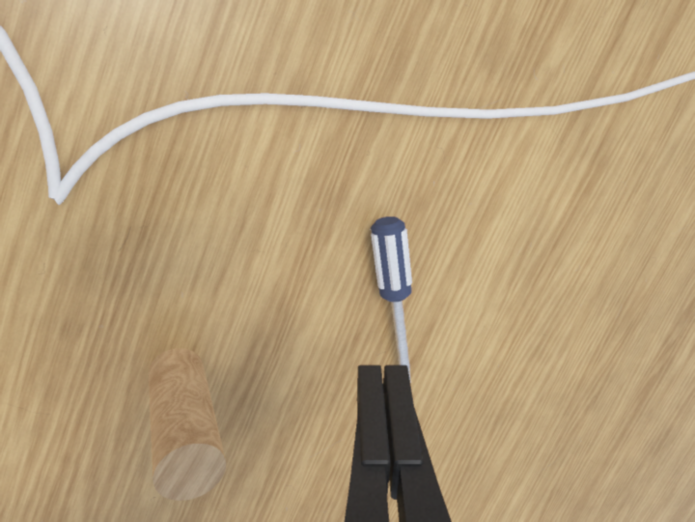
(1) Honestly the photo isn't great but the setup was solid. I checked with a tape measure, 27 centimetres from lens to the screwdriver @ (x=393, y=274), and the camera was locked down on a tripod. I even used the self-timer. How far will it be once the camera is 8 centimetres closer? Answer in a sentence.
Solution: That comes to 19 centimetres.
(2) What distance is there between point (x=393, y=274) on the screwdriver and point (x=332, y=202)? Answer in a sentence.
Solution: It comes to 5 centimetres.
